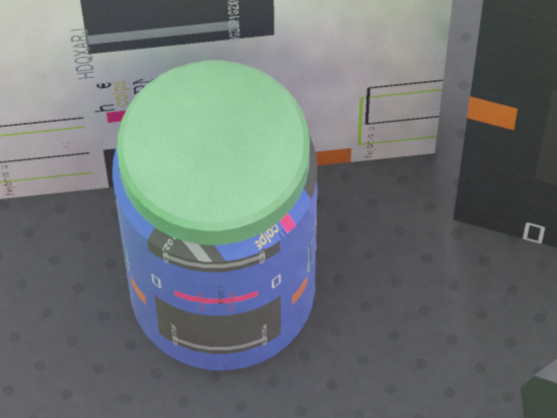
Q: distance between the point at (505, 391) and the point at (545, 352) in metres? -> ~0.022 m
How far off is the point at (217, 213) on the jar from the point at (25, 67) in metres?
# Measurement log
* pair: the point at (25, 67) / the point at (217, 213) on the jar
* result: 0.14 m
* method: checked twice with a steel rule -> 0.14 m
